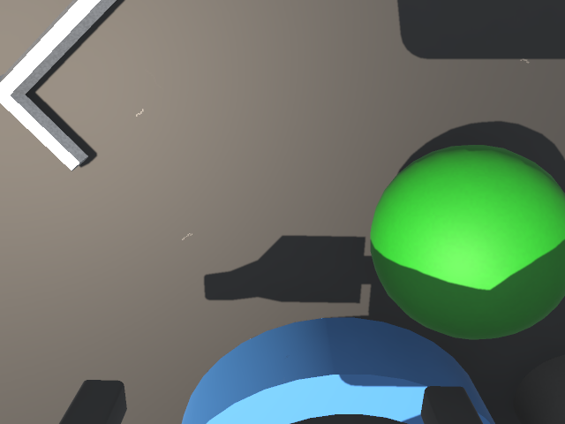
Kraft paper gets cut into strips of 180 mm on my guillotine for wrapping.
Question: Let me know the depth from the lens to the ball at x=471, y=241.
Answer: 82 mm.

